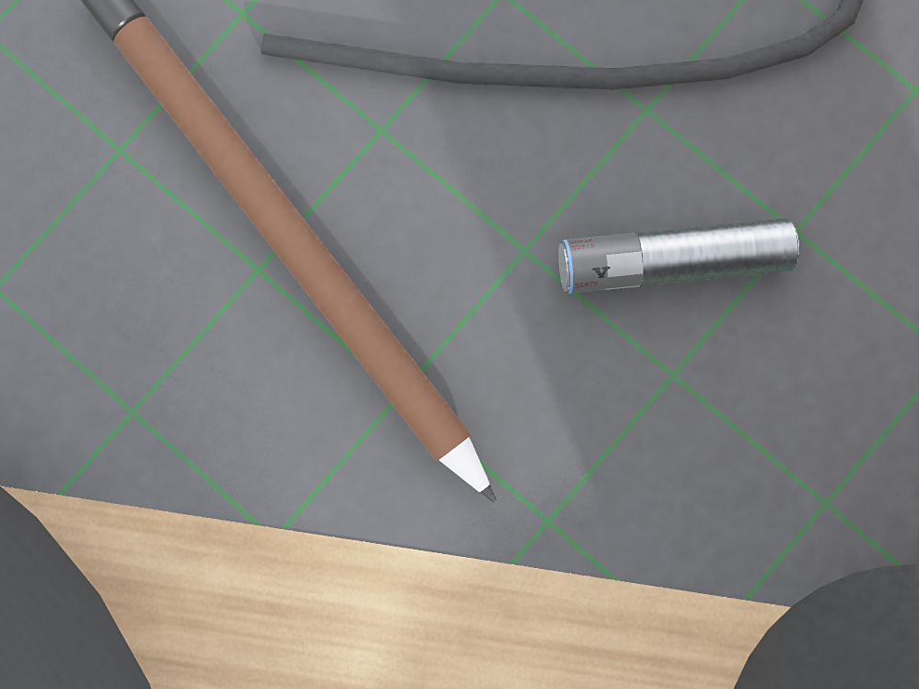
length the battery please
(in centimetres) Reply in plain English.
It's about 4.6 cm long.
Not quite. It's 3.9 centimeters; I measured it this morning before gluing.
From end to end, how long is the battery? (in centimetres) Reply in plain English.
Using the given value, 3.9 cm.
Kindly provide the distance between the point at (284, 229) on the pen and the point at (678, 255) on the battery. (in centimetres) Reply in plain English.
6.5 cm
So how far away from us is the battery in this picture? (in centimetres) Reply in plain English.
That's 20.6 cm.
